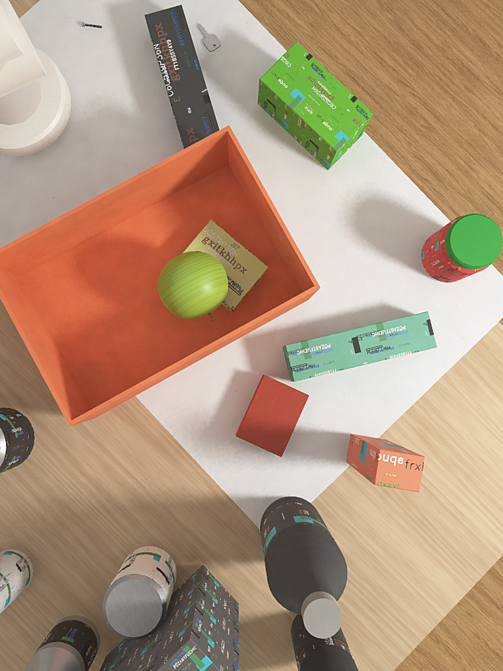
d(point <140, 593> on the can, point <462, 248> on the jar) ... 0.499 metres
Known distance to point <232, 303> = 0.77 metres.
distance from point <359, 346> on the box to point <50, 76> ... 0.472 metres
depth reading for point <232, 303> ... 0.77 metres
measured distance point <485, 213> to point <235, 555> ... 1.216 metres
